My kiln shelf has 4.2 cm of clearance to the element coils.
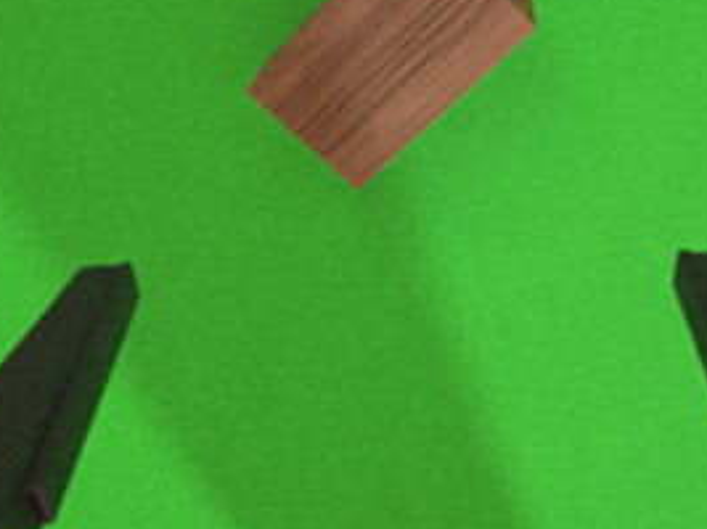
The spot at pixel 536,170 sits 24.2 cm from the camera.
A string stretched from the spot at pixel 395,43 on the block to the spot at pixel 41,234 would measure 13.3 cm.
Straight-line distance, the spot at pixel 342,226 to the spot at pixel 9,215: 10 cm.
